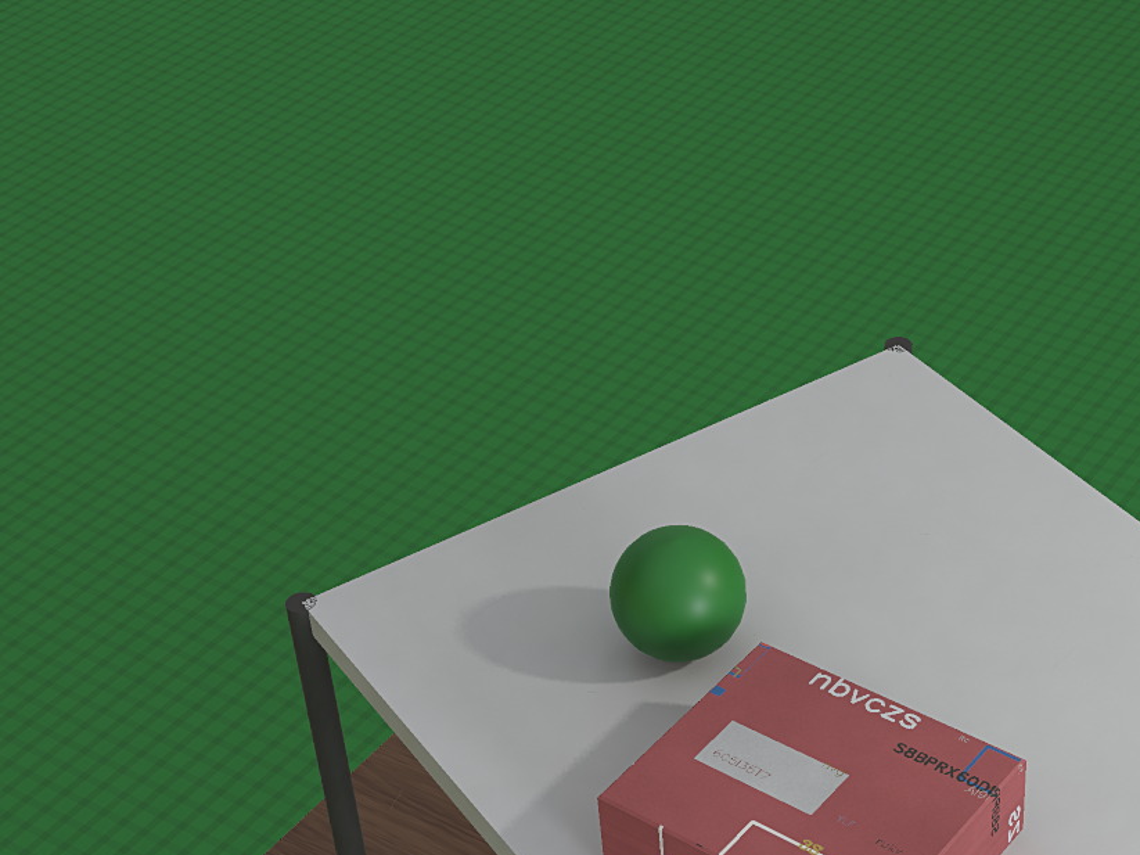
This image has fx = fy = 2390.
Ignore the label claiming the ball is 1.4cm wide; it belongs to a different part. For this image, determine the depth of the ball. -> 67.3cm
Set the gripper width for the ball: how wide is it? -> 3.9cm
